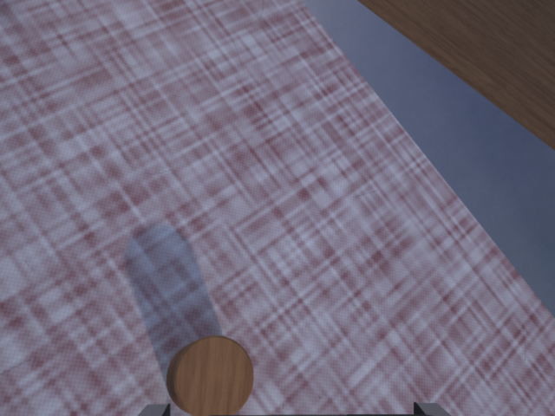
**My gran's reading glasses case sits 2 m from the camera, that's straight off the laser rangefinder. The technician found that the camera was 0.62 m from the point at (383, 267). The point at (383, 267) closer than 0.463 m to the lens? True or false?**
false

